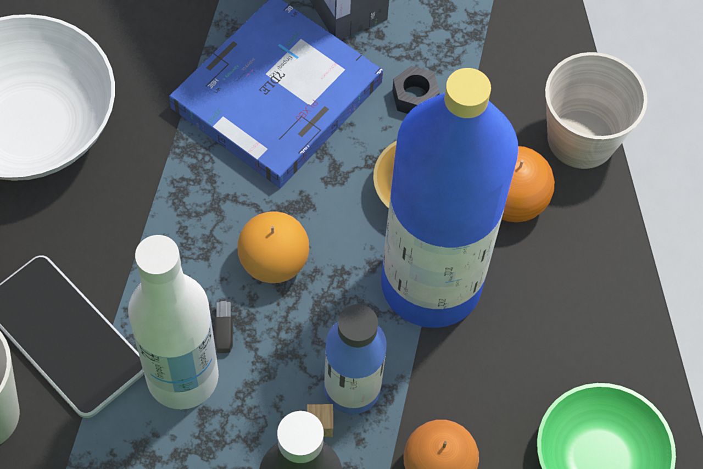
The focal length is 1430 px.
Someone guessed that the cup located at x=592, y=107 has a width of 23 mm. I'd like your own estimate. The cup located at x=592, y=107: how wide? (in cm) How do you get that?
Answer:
Depth ≈ 124.3 cm
Edge pixels: (550, 75), (625, 138)
Size in pixels = sqrt((625 - 550)^2 + (138 - 75)^2) = 98 px
Real size = depth * size in pixels / focal length = 124.3 * 98 / 1430 = 8.5 cm
